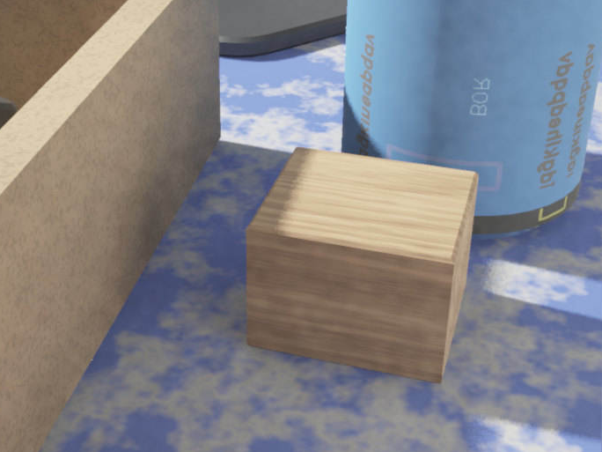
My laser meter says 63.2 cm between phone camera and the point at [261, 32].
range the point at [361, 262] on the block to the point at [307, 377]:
5.1 cm
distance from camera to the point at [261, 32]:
63.2 cm
